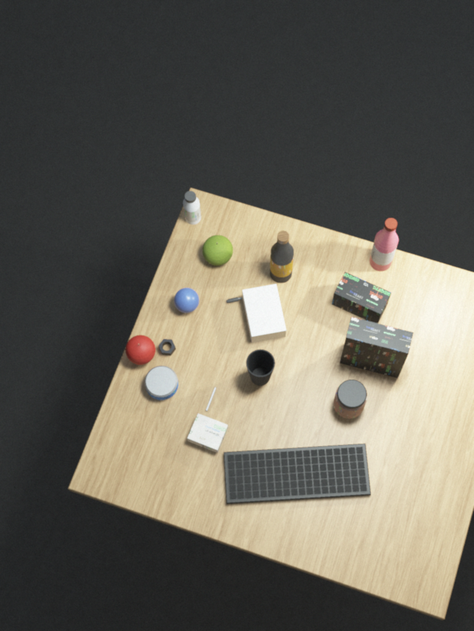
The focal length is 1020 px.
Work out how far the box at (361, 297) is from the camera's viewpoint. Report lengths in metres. 2.64 m
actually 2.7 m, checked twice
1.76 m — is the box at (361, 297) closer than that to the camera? no
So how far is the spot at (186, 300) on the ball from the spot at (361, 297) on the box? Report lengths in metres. 0.46 m
